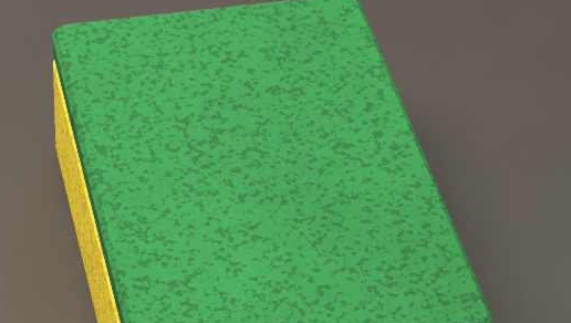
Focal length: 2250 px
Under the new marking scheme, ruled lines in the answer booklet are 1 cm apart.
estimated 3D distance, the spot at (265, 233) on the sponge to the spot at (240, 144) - 2.4 cm.
